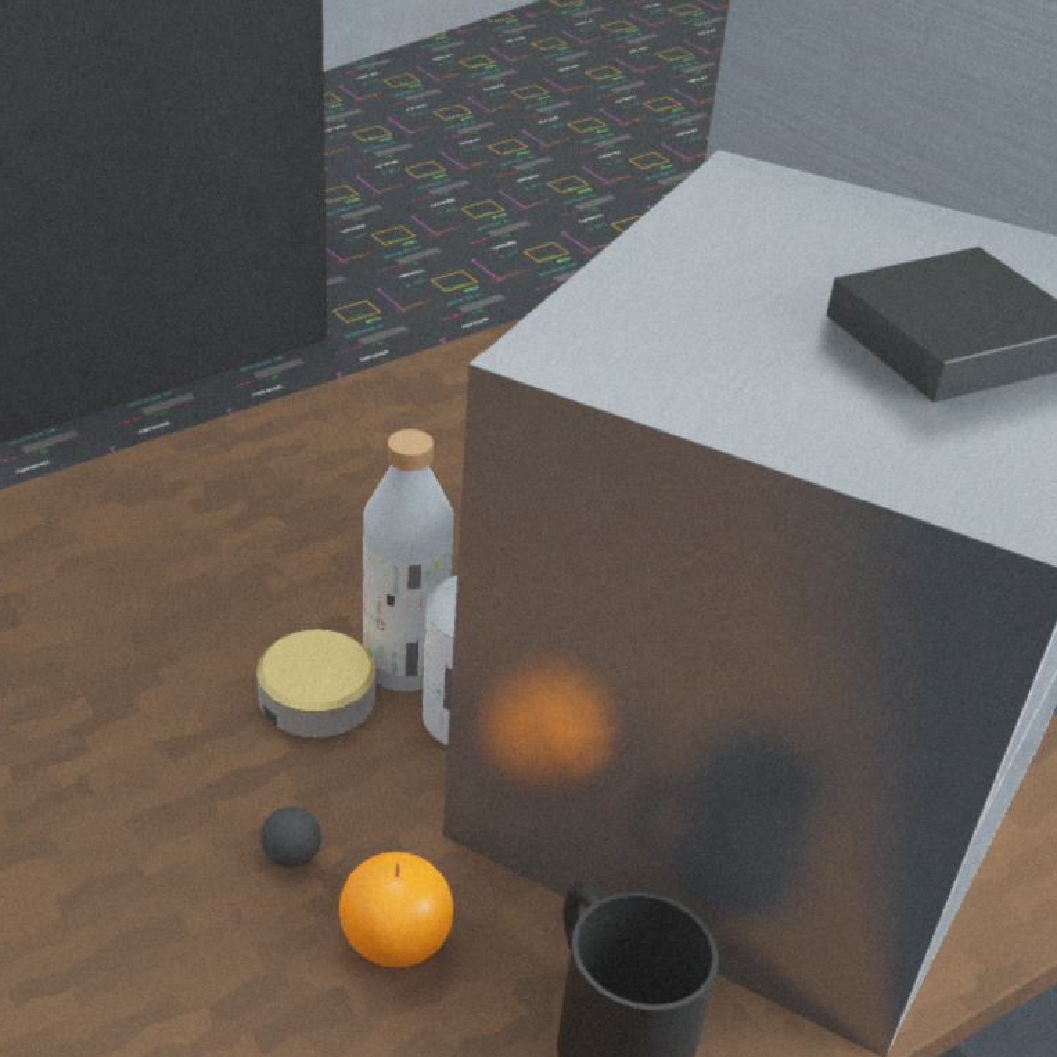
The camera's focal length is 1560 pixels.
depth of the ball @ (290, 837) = 991 mm
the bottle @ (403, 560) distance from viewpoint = 1061 mm
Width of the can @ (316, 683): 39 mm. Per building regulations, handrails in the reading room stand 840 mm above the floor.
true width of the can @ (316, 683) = 39 mm
